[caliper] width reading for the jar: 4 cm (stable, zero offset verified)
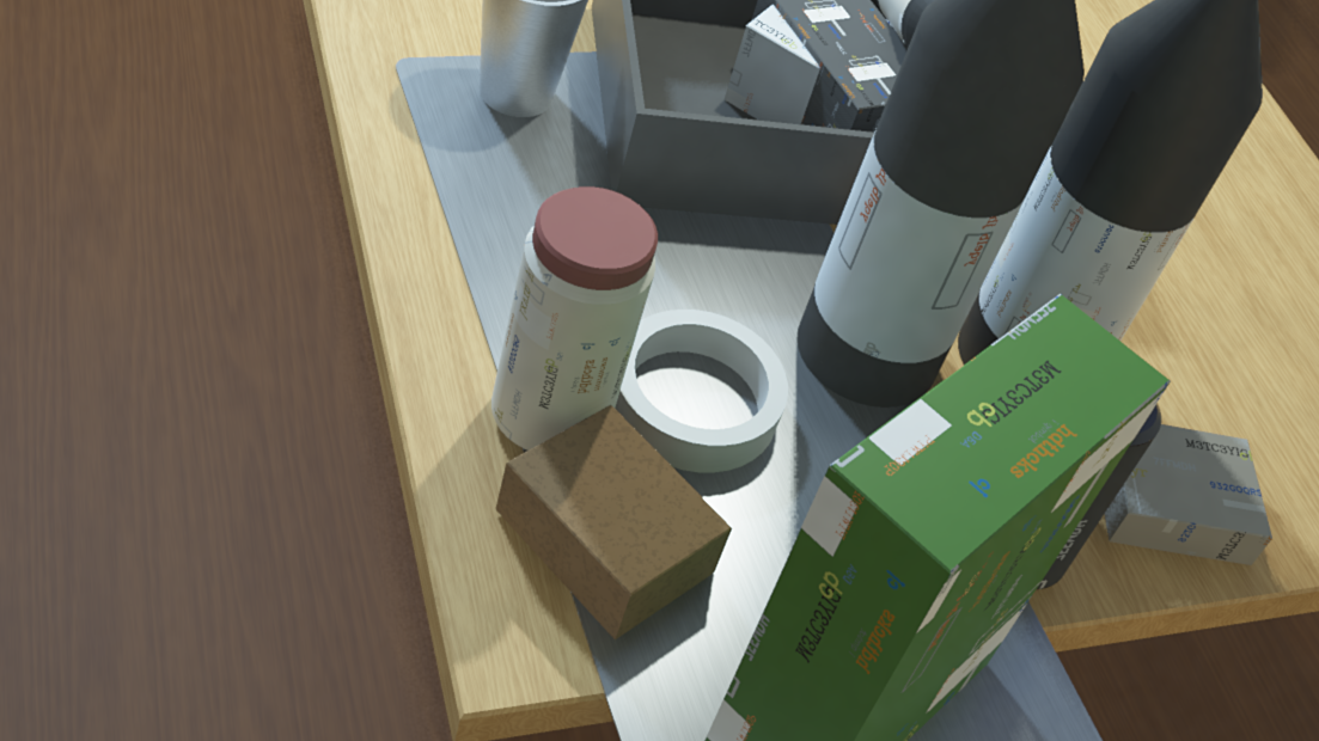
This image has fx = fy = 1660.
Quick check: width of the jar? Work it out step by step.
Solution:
Real span = 4.0 cm (given)
There's nothing to calculate: the width is 4.0 cm.
